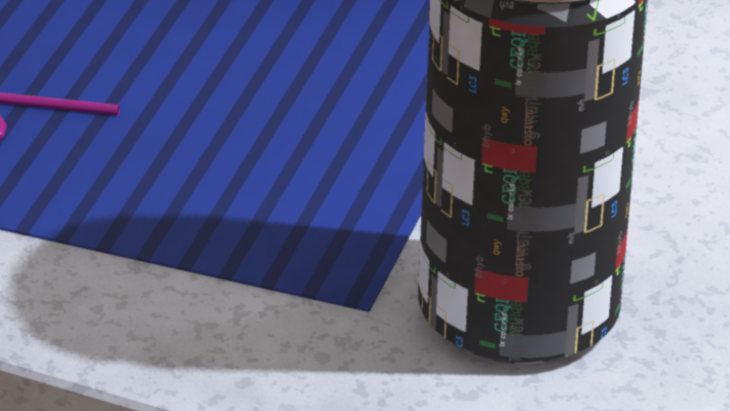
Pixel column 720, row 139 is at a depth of 115.4cm.
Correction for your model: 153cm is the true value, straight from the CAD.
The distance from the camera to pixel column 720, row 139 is 153cm.
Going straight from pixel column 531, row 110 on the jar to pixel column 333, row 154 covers 22.1cm.
